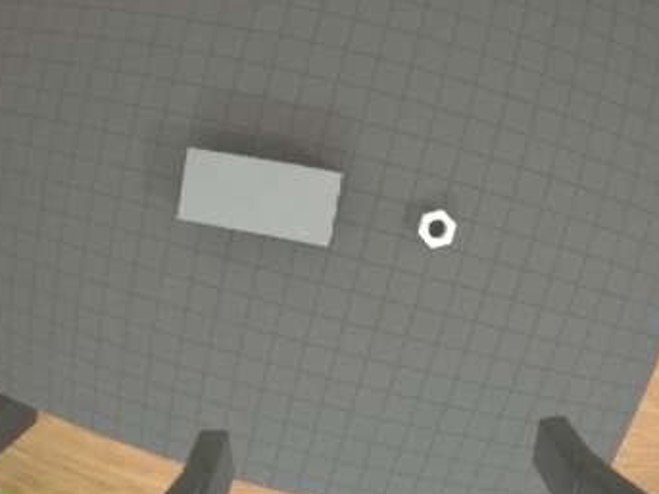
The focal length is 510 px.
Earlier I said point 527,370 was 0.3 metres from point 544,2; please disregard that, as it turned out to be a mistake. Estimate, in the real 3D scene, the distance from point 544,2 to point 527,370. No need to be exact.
0.32 metres
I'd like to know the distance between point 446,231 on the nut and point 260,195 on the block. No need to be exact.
0.15 metres
